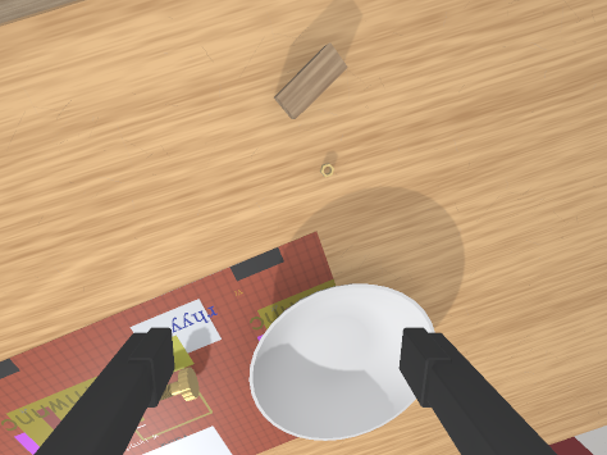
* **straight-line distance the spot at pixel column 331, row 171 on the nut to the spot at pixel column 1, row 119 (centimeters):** 23.7
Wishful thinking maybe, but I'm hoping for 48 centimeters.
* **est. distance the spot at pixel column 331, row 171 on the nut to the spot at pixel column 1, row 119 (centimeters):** 23.7
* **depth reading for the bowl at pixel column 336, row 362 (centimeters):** 34.1
